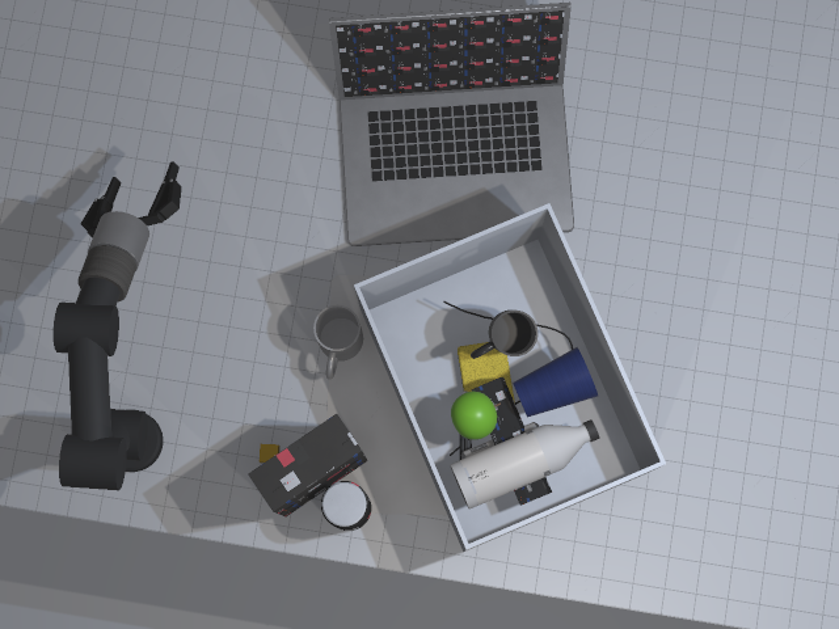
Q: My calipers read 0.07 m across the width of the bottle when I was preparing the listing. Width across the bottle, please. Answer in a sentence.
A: In reality, the bottle is 0.07 m wide.
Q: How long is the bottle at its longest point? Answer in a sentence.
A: Along its longest axis, the bottle measures 0.22 m.
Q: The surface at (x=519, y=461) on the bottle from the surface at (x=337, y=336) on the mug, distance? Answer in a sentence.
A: Going straight from the surface at (x=519, y=461) on the bottle to the surface at (x=337, y=336) on the mug covers 0.38 m.
